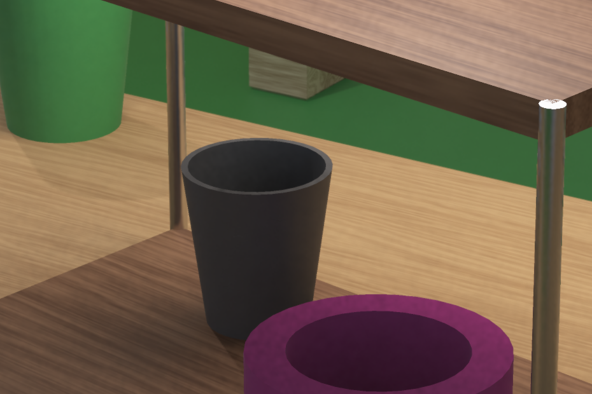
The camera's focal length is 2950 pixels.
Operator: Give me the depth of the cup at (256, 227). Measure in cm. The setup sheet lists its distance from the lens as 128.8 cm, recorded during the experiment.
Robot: 128.8
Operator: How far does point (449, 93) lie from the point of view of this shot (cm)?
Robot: 98.1
